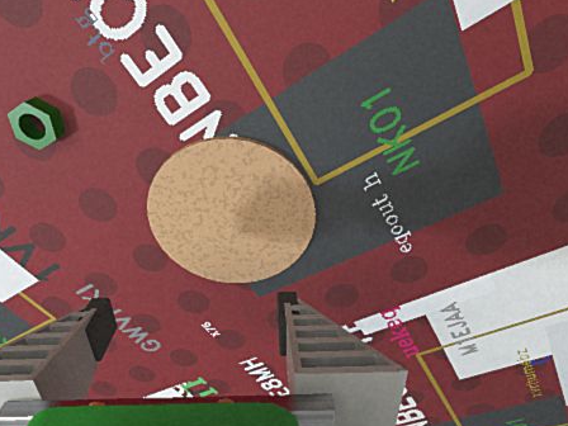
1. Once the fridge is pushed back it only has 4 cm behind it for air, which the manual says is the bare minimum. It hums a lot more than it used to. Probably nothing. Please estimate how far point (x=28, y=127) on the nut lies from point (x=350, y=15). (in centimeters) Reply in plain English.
From point (x=28, y=127) on the nut to point (x=350, y=15) it is 15.3 cm.
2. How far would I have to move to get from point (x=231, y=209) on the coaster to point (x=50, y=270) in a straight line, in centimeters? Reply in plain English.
Straight-line distance, point (x=231, y=209) on the coaster to point (x=50, y=270): 12.9 cm.
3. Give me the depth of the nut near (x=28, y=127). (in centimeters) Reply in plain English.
Seen from the camera, the nut near (x=28, y=127) lies at a depth of 16.6 cm.
